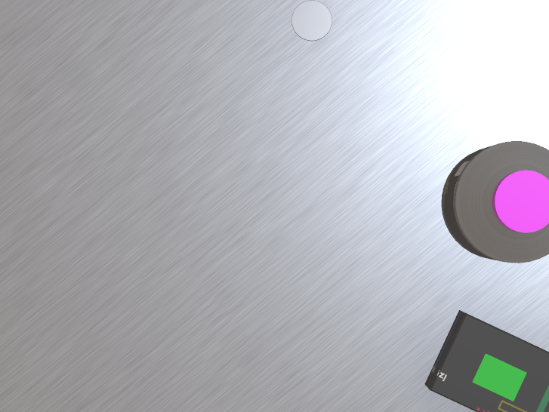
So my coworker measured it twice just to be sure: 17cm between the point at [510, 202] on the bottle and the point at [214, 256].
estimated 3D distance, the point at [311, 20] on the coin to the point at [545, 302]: 17cm.
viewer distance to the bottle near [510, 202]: 87cm.
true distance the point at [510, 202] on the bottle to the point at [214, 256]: 17cm.
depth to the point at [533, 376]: 95cm.
